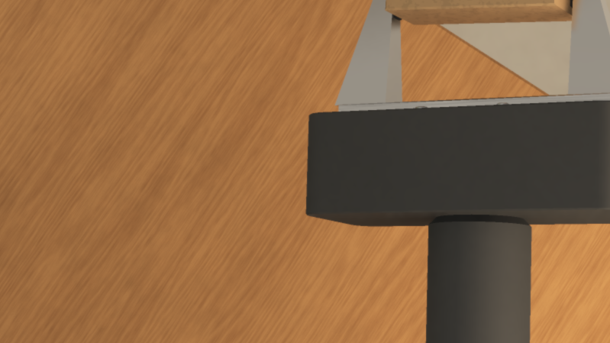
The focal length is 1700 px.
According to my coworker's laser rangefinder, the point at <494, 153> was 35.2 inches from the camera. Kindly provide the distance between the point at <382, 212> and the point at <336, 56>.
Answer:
13.6 inches.
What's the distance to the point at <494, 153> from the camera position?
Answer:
35.2 inches.
